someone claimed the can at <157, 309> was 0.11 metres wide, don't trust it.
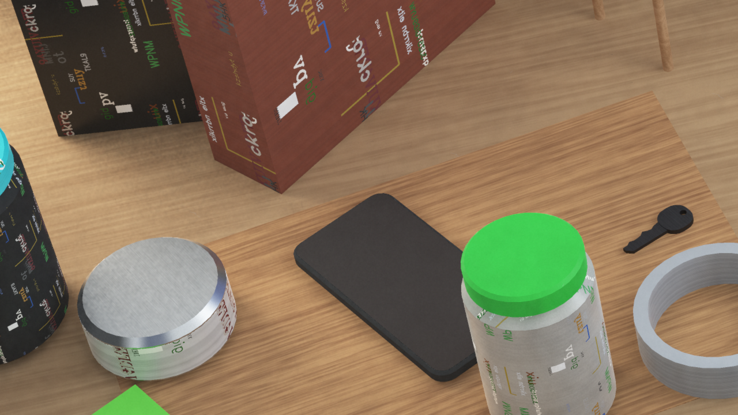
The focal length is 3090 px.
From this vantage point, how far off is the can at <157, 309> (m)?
approx. 1.7 metres

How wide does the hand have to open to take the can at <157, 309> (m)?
approx. 0.08 metres

